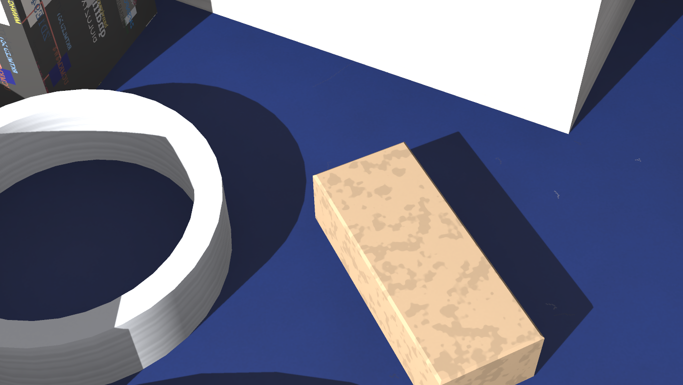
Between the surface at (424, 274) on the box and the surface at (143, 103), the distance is 10.3 cm.
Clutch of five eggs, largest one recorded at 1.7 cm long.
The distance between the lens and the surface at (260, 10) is 33.6 cm.
